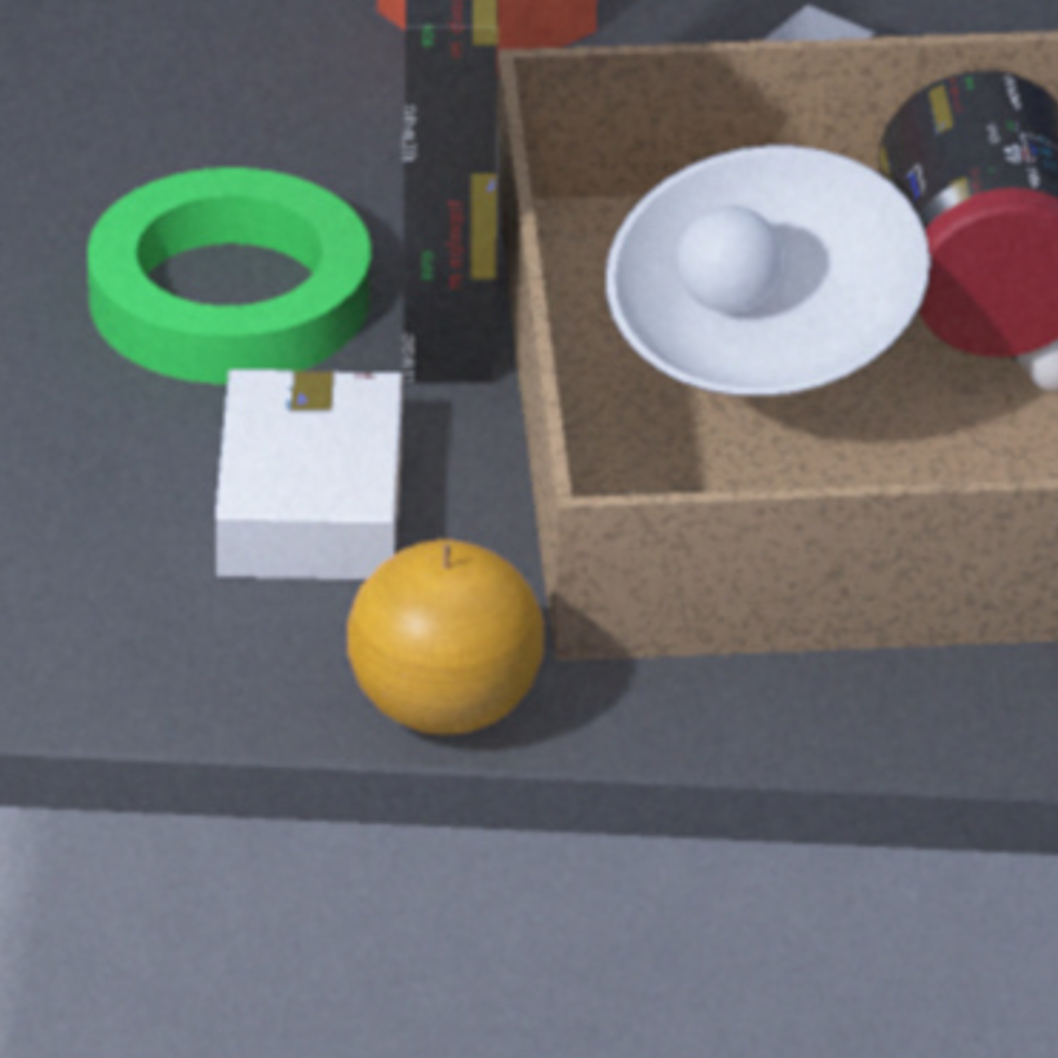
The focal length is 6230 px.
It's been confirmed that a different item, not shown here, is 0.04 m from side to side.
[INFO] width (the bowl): 0.13 m.
